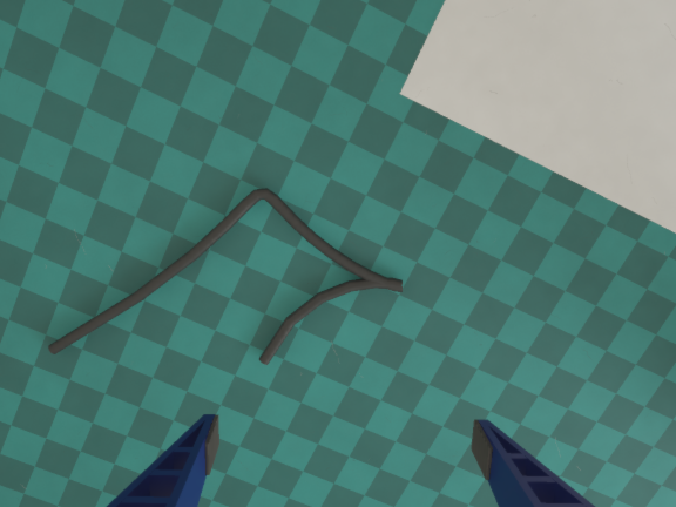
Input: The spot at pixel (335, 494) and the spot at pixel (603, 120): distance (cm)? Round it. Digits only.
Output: 27
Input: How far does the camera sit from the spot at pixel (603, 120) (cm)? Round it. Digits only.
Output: 27
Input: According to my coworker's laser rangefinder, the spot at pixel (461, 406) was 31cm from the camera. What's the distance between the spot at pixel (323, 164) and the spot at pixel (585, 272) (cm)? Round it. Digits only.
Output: 16
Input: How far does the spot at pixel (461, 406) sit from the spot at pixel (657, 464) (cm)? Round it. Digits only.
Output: 13
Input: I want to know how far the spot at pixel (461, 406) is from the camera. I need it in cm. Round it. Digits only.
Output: 31
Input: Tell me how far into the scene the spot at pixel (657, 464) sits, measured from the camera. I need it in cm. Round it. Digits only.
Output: 33
